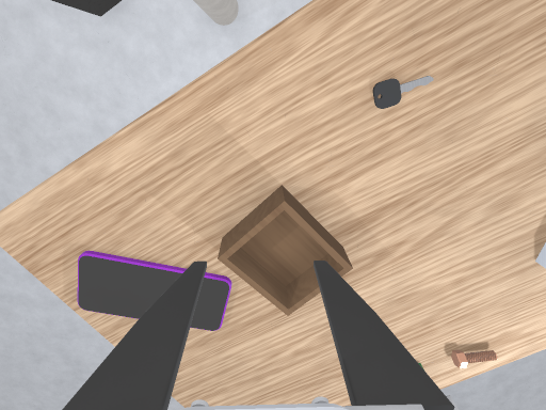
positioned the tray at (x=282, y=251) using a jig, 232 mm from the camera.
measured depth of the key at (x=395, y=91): 187 mm
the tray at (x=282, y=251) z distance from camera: 232 mm
